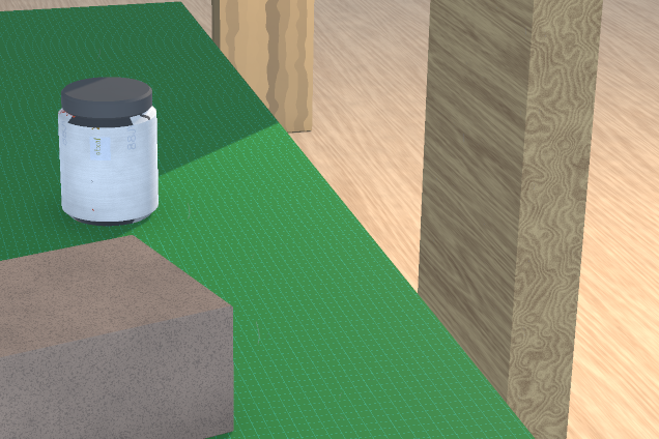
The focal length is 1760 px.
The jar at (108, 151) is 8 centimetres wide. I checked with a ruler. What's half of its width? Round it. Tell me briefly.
That would be 4 centimetres.
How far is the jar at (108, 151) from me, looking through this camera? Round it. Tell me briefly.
The distance between the lens and the jar at (108, 151) is 143 centimetres.
